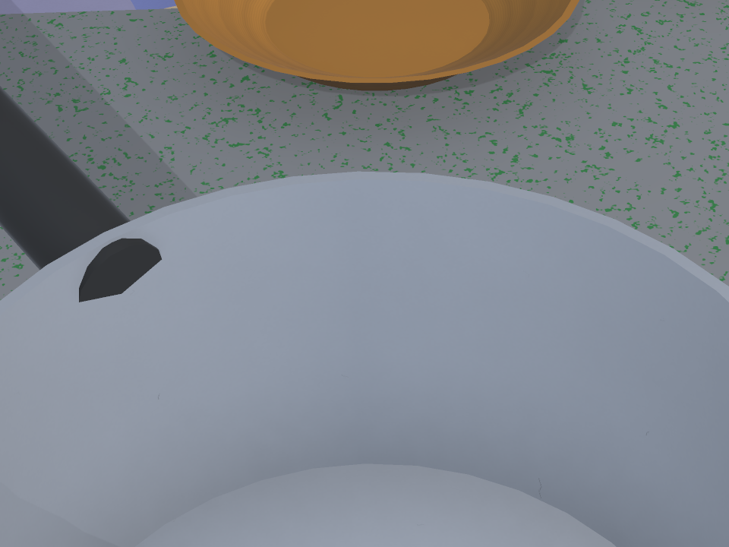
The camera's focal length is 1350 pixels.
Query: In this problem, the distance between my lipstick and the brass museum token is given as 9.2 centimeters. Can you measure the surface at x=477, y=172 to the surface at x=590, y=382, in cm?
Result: 16.3
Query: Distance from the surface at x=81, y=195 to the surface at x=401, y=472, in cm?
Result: 11.6
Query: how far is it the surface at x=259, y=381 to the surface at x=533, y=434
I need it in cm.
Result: 6.9
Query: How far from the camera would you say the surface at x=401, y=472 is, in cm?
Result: 35.6
